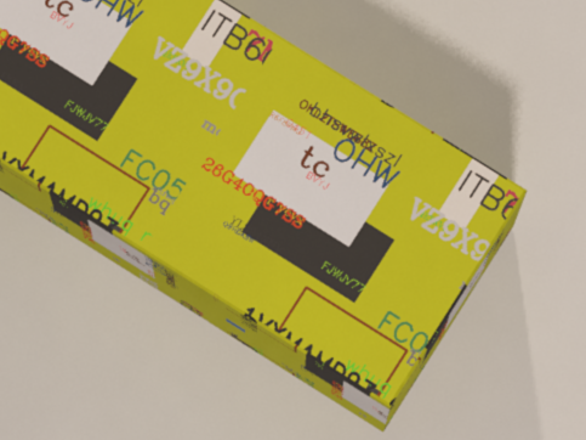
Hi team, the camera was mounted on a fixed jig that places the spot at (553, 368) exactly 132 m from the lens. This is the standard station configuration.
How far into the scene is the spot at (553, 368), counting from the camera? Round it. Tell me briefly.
I think there's been a mix-up: it looks like 132 cm, not 132 m.

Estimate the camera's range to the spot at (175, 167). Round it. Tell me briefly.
Maybe 125 cm.

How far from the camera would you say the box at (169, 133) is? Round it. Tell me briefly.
About 125 cm.

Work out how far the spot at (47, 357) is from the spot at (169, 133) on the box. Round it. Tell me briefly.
Straight line: 10 cm.

